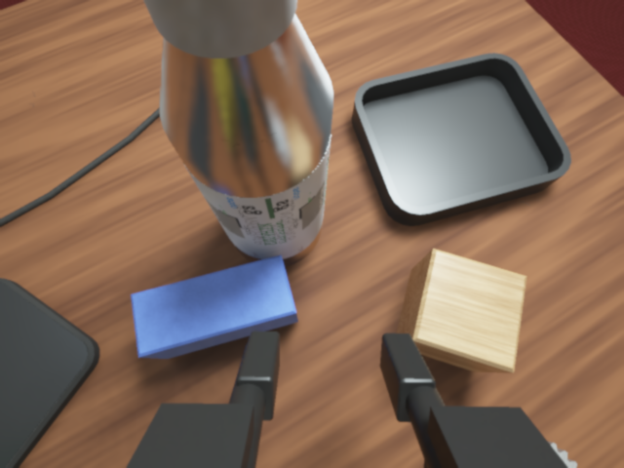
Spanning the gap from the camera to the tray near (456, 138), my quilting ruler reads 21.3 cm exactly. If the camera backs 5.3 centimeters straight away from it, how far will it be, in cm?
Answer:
26.6 centimeters
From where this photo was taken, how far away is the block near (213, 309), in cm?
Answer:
15.1 centimeters
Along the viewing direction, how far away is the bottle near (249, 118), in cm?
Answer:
8.7 centimeters
